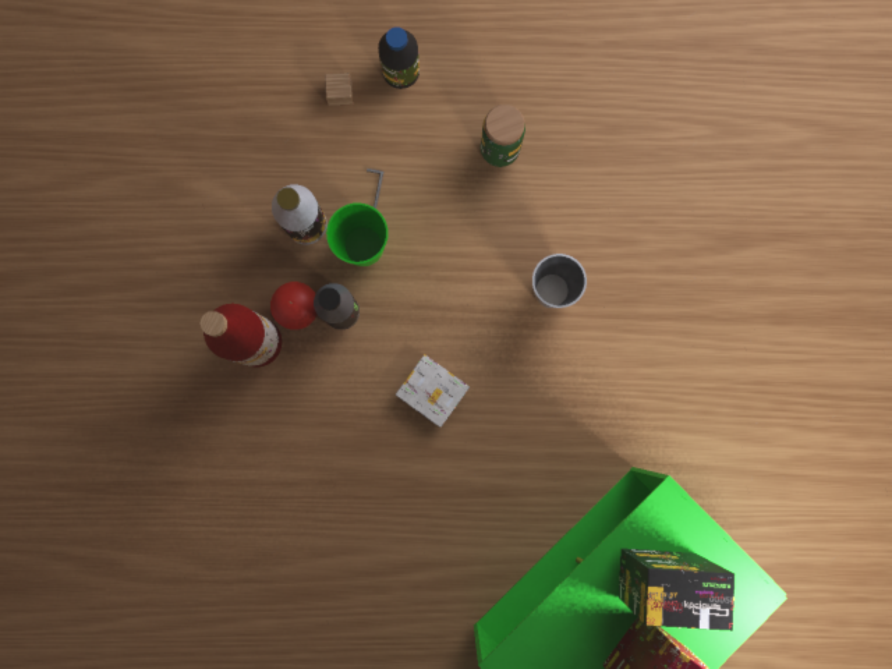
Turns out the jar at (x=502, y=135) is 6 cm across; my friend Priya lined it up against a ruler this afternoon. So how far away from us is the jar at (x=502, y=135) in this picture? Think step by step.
Physical size = 6.0 cm (as stated)
Edge pixels: (481, 135), (523, 135)
Size in the image = 523 - 481 = 42 px
Focal length ≈ 1040 px
Depth = focal length × physical size / size in the image = 1040 × 6.0 / 42 = 148.6 cm
